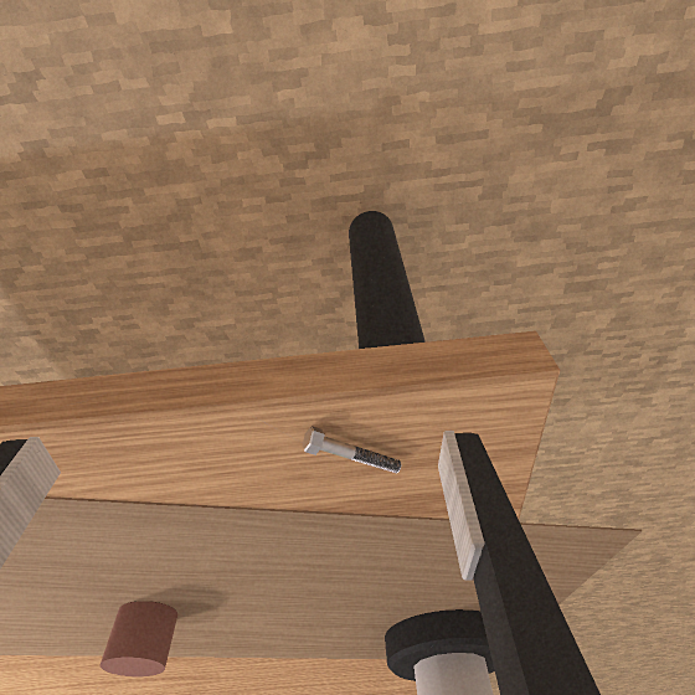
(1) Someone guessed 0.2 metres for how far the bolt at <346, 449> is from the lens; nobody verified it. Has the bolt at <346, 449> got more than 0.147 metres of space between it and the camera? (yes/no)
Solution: yes
